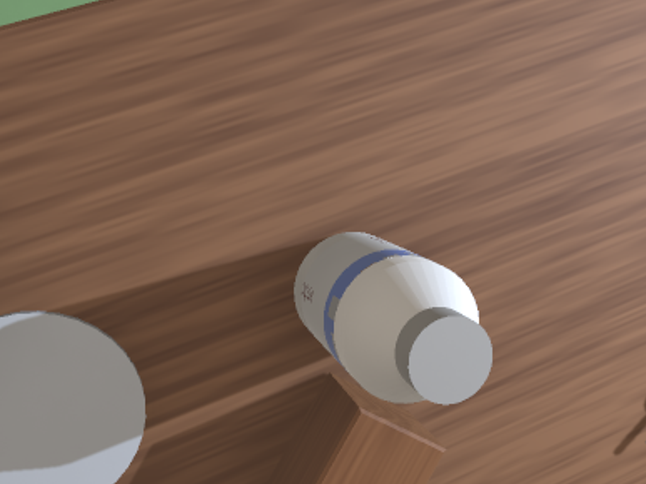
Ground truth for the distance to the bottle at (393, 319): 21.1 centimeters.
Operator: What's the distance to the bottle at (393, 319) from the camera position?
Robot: 21.1 centimeters
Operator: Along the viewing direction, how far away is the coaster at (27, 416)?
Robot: approx. 26.3 centimeters
